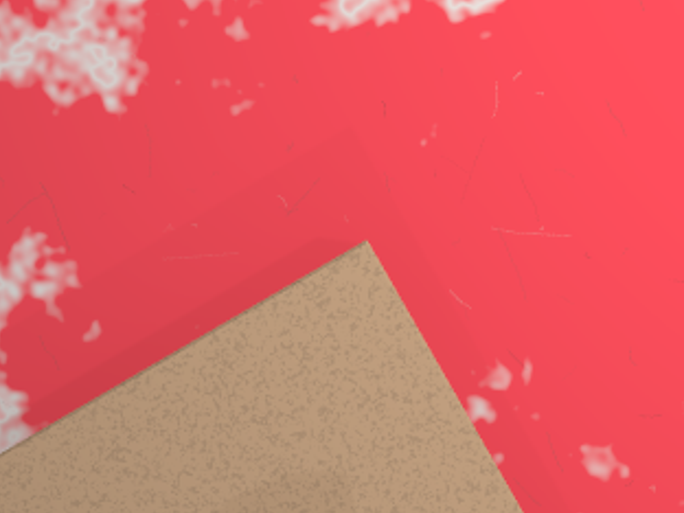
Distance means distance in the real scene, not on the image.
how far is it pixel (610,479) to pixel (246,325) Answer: About 0.107 m.
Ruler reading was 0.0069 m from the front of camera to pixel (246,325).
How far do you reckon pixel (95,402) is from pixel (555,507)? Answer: Around 0.124 m, point to point.
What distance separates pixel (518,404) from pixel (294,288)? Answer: I get 0.07 m.
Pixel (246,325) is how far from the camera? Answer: 0.0069 m can't be right. It looks like about 0.201 m.
